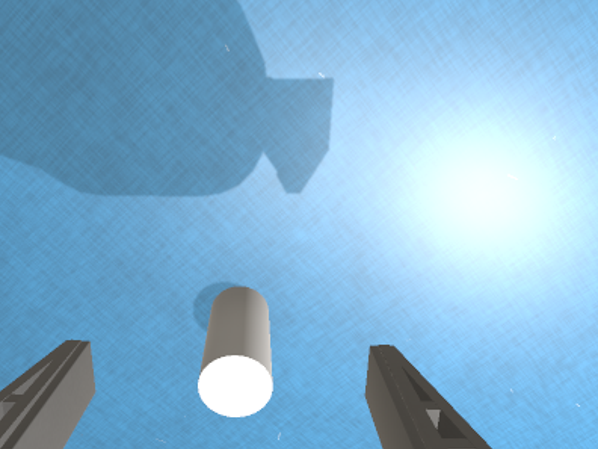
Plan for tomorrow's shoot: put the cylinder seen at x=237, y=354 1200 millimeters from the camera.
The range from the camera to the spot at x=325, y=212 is 271 millimeters.
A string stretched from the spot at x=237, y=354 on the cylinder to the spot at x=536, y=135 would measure 190 millimeters.
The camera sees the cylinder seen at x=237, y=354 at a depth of 213 millimeters.
